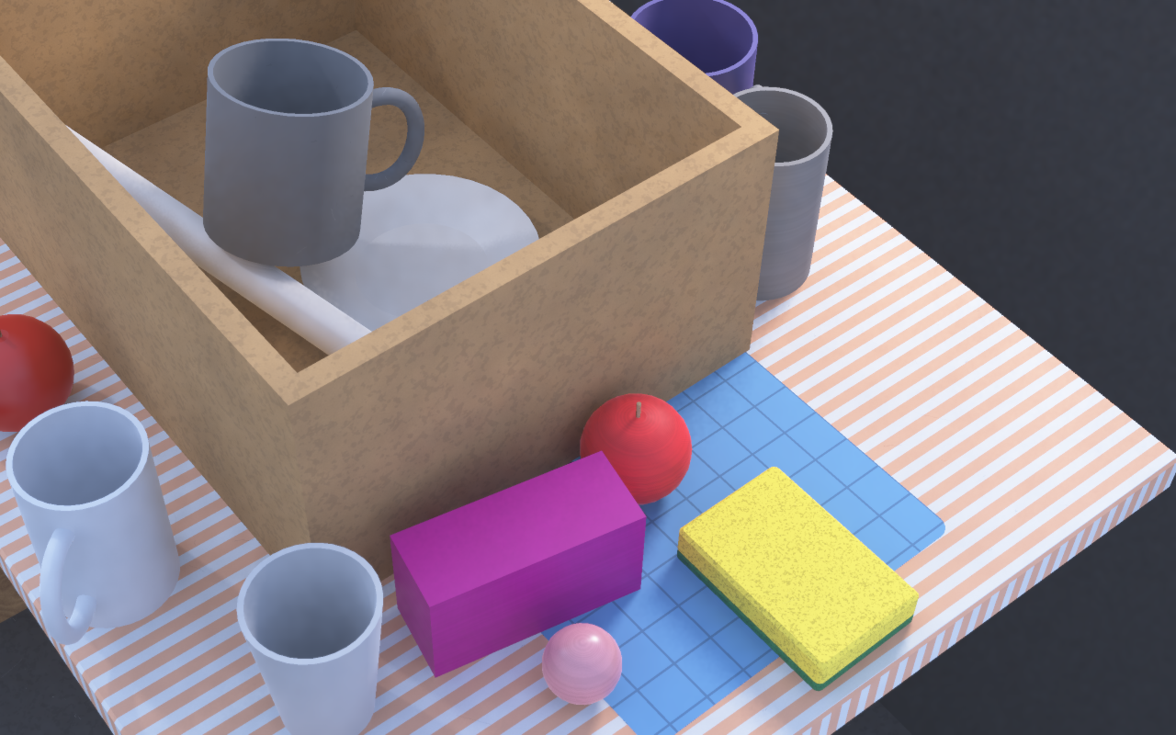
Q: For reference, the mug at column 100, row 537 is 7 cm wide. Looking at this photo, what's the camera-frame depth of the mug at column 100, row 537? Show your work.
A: Real span ≈ 7.0 cm (your figure)
Edges: (28, 534), (164, 500)
Apparent span = √((164 − 28)² + (534 − 500)²) = 140 px
Focal length ≈ 1780 px
Depth = focal length × real span / apparent span = 1780 × 7.0 / 140 = 89.0 cm
